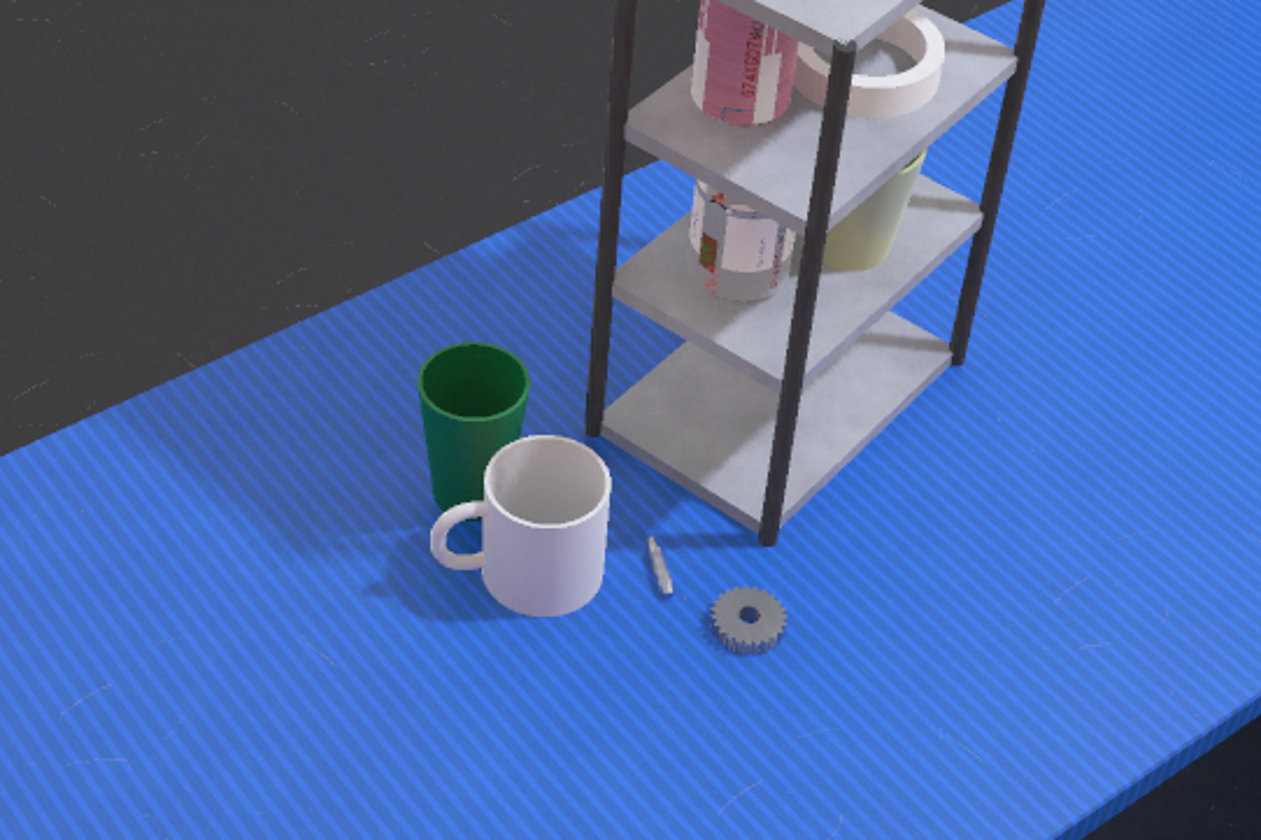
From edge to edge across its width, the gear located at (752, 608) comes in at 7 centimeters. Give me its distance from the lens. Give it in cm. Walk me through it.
Actual size = 7.0 cm, as given
Endpoints: (710, 613), (786, 628)
Size in the image = √((786 − 710)² + (628 − 613)²) = 77 px
Focal length ≈ 2290 px
Depth = focal length × actual size ÷ size in the image = 2290 × 7.0 ÷ 77 = 208.2 cm
